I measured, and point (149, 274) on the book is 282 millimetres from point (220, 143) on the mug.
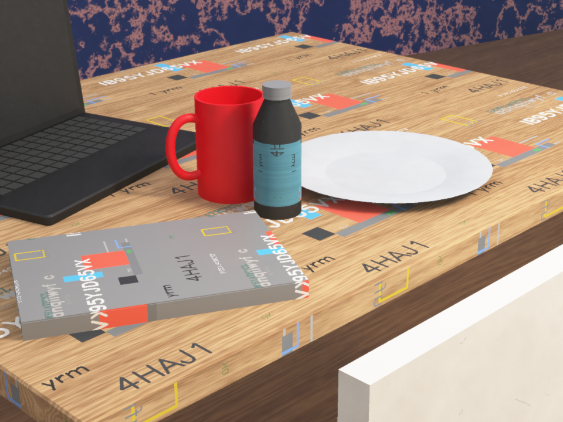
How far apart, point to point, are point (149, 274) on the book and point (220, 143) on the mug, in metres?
0.282
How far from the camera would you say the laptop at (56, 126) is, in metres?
1.699
